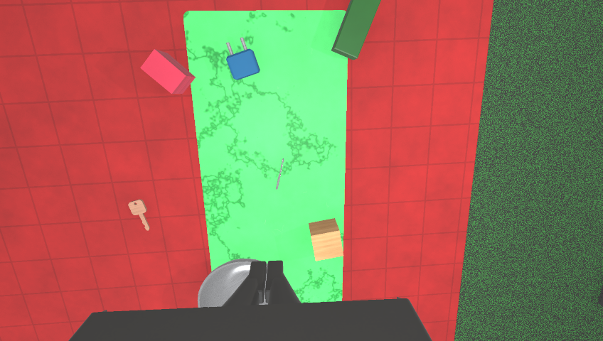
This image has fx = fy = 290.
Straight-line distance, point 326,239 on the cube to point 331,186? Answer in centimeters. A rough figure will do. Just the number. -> 8
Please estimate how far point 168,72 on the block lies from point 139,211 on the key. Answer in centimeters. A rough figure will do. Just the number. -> 22
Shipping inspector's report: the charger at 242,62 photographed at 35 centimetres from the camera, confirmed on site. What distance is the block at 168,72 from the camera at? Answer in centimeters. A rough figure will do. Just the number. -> 33
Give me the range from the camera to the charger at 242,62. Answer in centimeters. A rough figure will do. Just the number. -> 35
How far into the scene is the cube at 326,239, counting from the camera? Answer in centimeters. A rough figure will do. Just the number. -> 40
